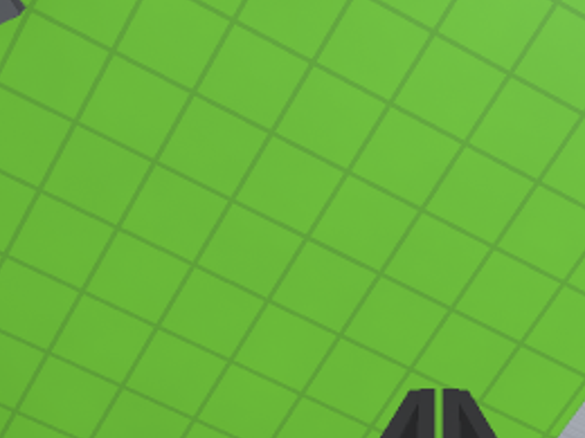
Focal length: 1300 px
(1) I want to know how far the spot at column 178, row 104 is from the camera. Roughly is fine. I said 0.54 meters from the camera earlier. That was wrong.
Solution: Around 0.46 meters
